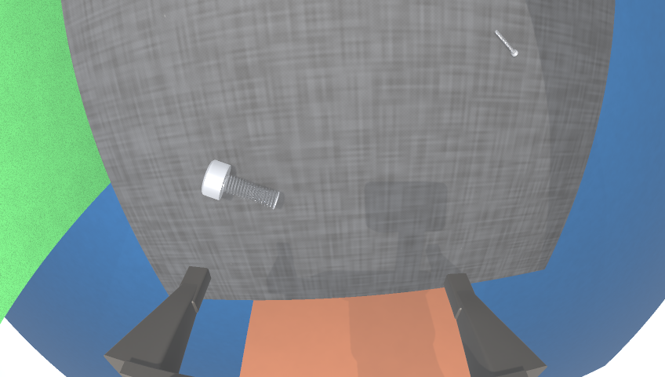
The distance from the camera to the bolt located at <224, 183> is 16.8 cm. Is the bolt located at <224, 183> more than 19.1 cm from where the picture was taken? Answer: no
